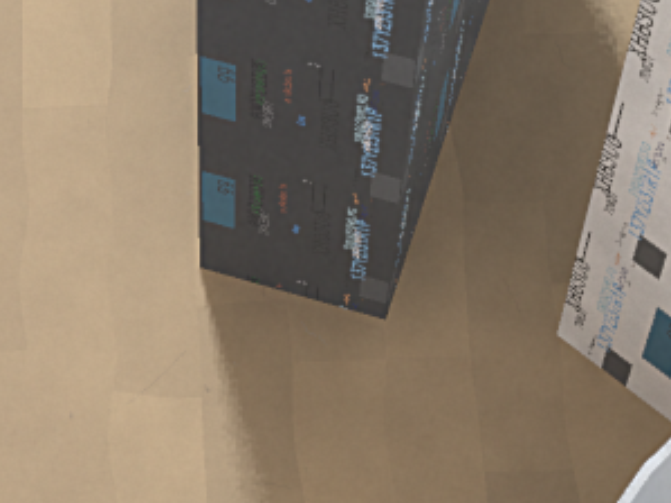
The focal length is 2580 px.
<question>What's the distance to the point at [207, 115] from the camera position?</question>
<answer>0.752 m</answer>
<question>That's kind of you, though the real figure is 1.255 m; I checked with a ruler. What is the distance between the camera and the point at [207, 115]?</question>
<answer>1.255 m</answer>
